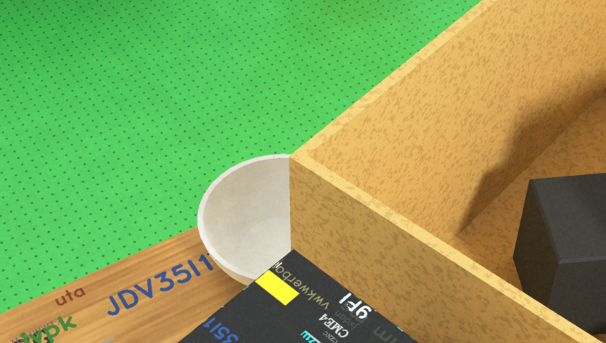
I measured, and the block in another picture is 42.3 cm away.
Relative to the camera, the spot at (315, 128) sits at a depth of 172.1 cm.
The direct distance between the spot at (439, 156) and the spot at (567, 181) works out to 7.1 cm.
